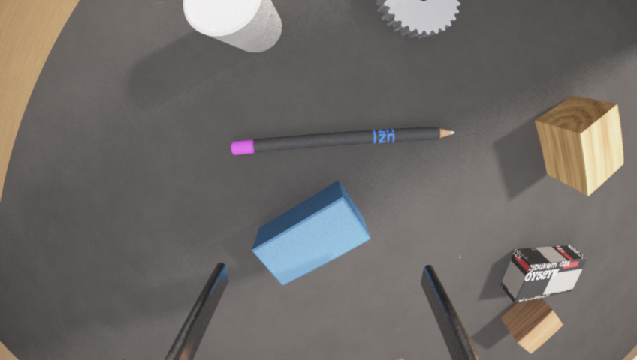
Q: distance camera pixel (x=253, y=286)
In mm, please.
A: 213 mm
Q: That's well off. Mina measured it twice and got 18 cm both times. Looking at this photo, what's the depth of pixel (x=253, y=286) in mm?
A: 180 mm
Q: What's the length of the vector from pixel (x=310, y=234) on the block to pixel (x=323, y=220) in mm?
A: 10 mm
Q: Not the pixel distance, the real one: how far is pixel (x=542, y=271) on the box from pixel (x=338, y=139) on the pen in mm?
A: 167 mm
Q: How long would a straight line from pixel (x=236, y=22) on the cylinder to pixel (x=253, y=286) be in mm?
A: 155 mm
